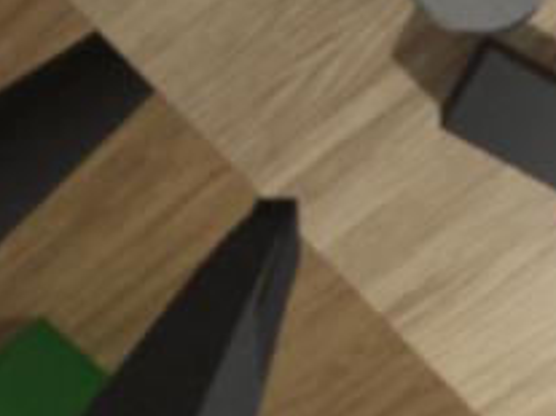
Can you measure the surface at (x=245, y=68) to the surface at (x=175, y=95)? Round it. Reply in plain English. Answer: Estimated: 0.05 m.
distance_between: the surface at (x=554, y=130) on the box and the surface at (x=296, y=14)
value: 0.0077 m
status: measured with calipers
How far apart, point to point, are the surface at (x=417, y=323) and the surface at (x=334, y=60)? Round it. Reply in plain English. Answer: Somewhere around 0.19 m.
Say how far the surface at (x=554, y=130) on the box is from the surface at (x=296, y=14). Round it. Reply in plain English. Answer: 0.0077 m can't be right. It looks like about 0.16 m.
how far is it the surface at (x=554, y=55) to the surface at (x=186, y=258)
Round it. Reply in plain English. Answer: ~1.08 m
